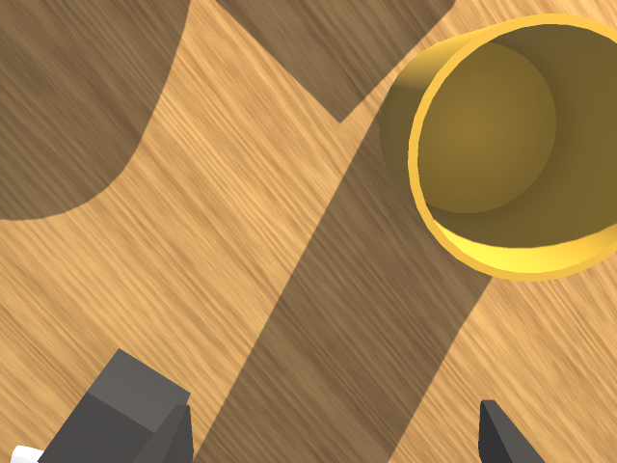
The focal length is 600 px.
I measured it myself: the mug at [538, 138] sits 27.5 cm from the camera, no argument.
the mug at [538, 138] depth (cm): 27.5
